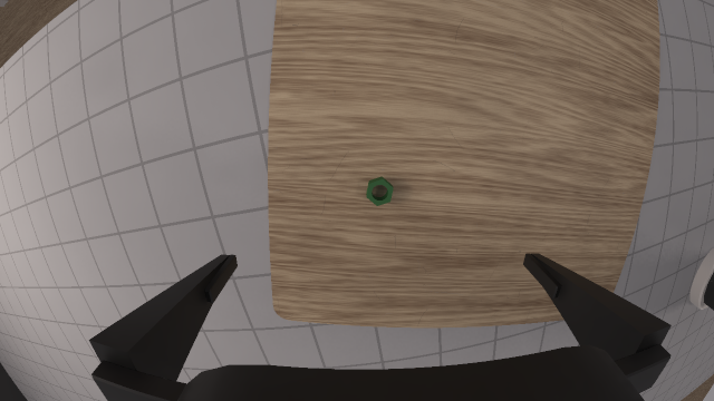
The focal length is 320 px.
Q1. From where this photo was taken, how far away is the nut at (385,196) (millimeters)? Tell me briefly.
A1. Measured from the camera, the nut at (385,196) is 210 mm away.

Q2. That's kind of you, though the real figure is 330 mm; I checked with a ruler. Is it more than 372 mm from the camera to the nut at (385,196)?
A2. no

